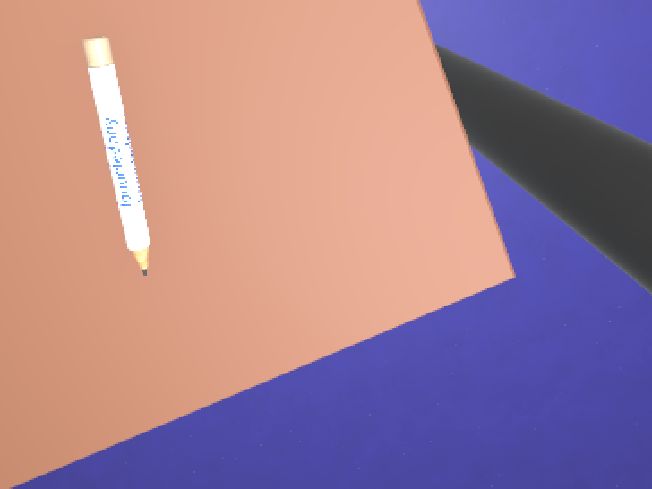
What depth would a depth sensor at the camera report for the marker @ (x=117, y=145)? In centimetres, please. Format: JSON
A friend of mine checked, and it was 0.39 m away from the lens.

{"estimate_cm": 39}

